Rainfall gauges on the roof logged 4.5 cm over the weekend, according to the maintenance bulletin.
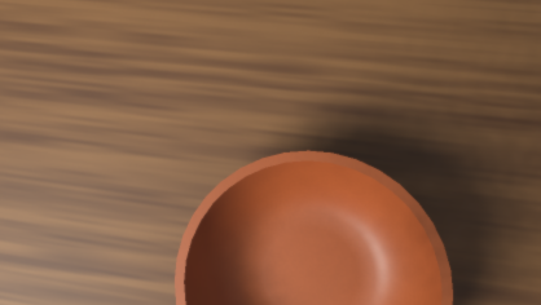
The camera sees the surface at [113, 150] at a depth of 21.8 cm.
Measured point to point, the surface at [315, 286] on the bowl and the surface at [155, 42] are 10.1 cm apart.
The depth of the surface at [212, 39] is 21.5 cm.
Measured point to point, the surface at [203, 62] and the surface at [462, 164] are 9.3 cm apart.
